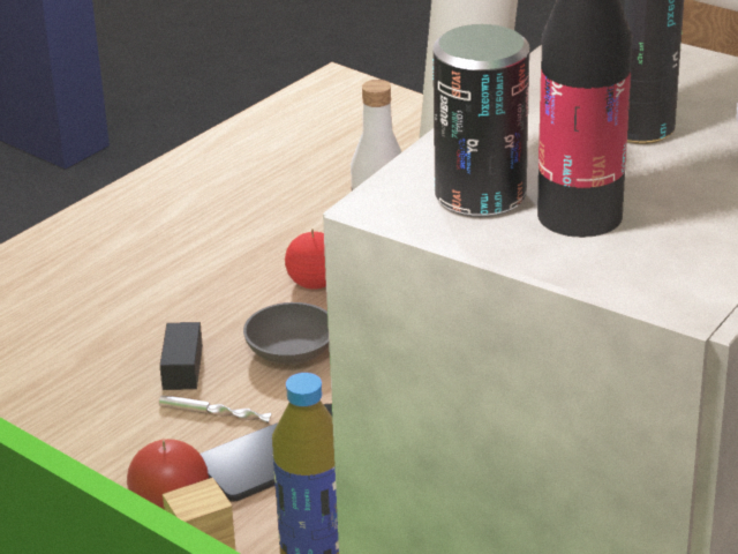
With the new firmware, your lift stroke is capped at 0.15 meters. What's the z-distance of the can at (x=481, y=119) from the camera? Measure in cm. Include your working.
Actual span ≈ 6.4 cm
Edges: (434, 120), (527, 120)
Span in the image = 527 - 434 = 93 px
Focal length ≈ 1860 px
Depth = focal length * actual span / span in the image = 1860 * 6.4 / 93 = 128.0 cm
